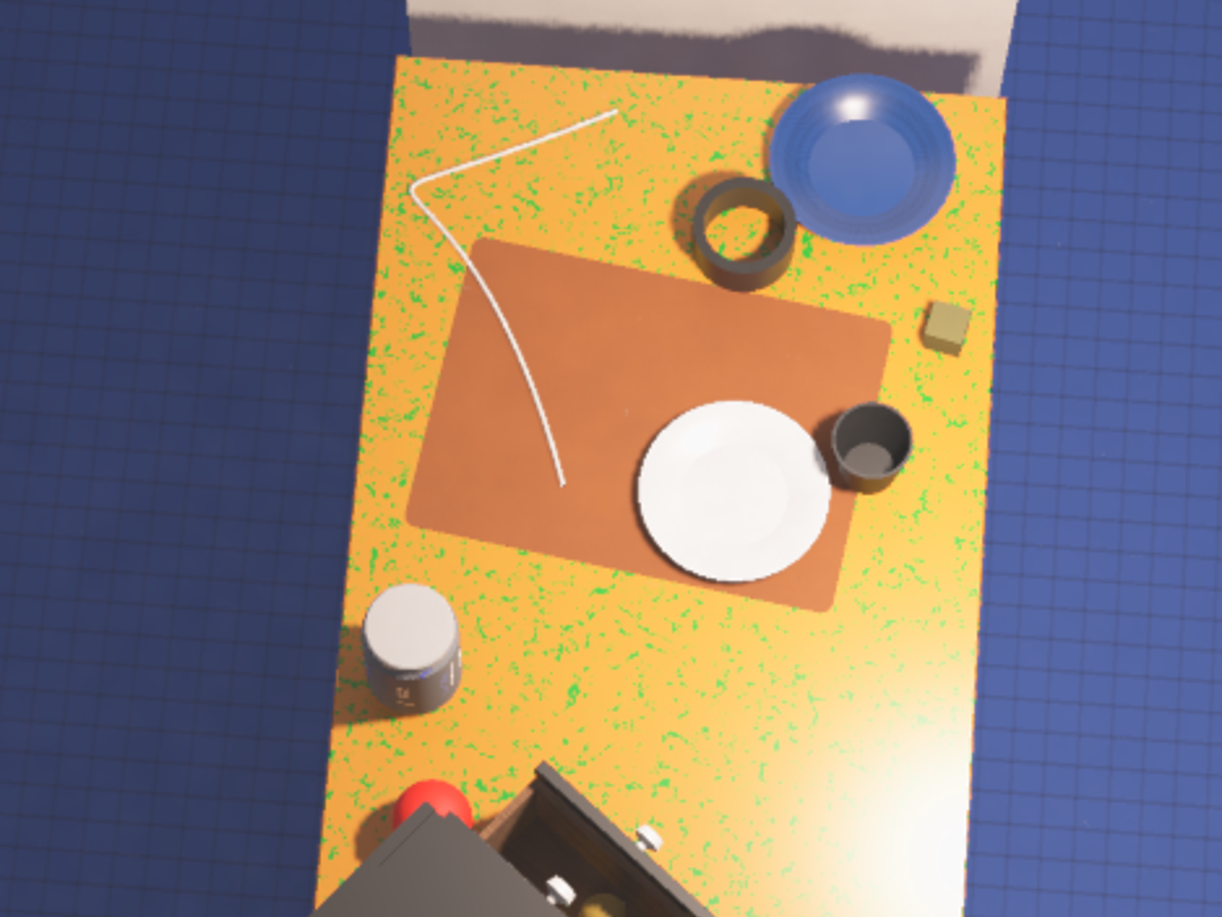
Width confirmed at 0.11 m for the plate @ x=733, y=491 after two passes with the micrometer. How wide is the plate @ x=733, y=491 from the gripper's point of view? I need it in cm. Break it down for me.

Real size = 11.0 cm (as stated)
No estimate is needed, so the answer is 11.0 cm.
